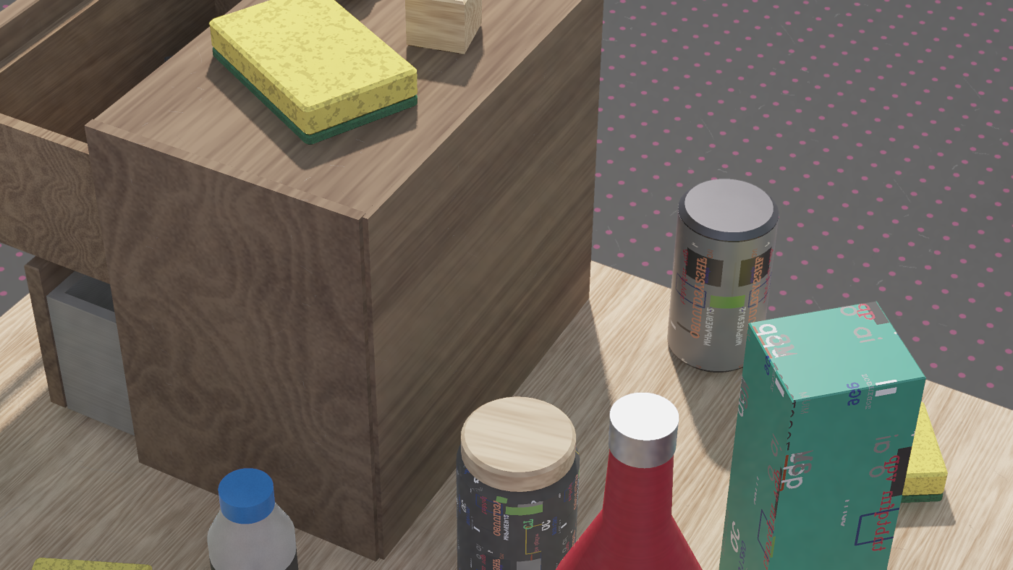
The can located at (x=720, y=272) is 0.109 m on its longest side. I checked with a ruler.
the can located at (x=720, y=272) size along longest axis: 0.109 m
